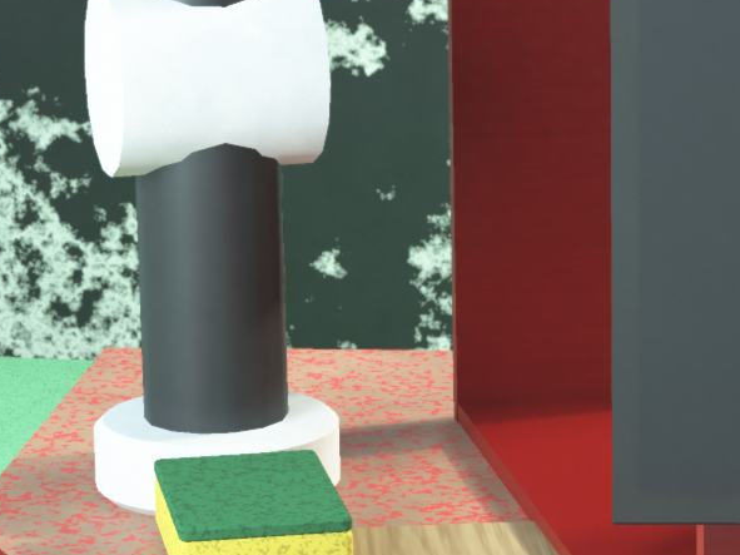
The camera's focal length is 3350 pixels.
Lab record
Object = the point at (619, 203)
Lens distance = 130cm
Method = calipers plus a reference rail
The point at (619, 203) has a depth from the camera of 130cm.
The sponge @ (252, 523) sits 164.5cm from the camera.
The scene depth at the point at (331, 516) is 165.3cm.
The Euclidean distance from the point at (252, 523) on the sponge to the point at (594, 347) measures 38.5cm.
